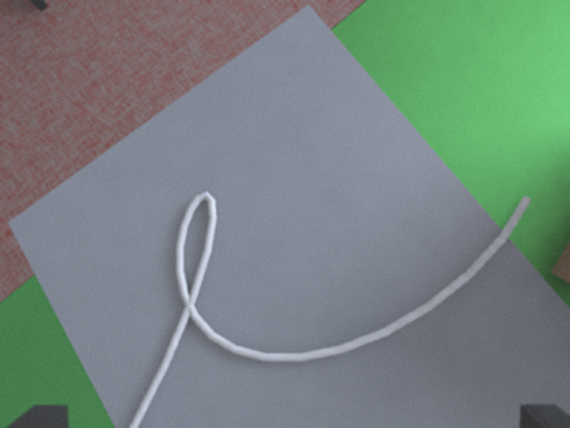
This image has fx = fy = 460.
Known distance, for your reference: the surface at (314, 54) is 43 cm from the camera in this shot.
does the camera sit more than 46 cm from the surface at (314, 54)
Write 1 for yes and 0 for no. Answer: 0
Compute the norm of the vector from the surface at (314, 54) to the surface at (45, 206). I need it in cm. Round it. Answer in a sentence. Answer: The direct distance between the surface at (314, 54) and the surface at (45, 206) works out to 30 cm.
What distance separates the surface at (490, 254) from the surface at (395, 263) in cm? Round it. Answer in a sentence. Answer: The straight-line distance between the surface at (490, 254) and the surface at (395, 263) is 7 cm.
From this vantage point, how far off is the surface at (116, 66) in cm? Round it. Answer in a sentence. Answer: In camera coordinates, the surface at (116, 66) has a depth of 180 cm.
